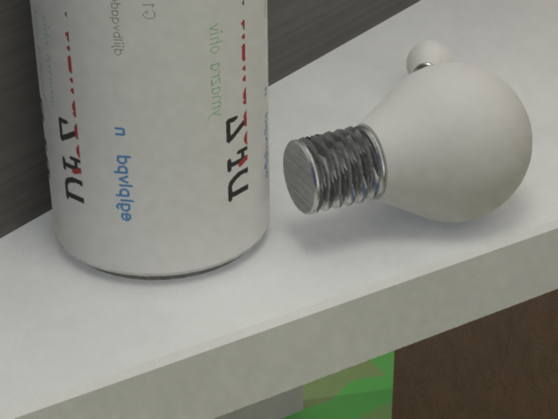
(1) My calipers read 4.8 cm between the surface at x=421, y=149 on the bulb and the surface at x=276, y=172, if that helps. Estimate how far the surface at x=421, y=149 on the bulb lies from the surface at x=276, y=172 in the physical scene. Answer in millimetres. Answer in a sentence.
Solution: It's 48 millimeters.
